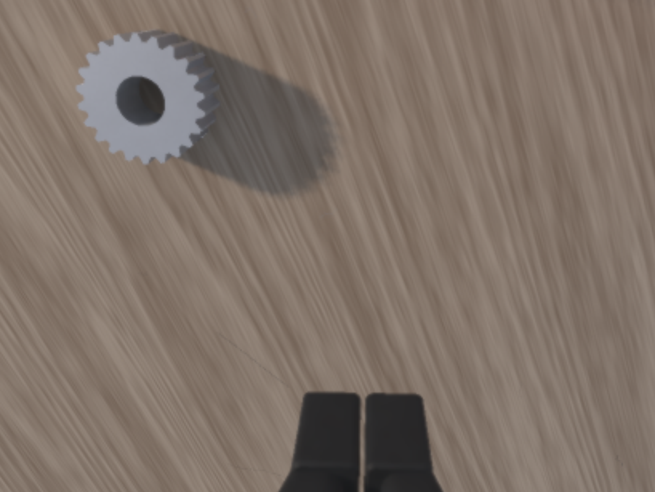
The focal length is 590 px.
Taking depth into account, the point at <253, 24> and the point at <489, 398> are 11.7 centimeters apart.
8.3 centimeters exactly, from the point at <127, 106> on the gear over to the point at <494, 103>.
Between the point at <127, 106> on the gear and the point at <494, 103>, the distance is 8.3 centimeters.
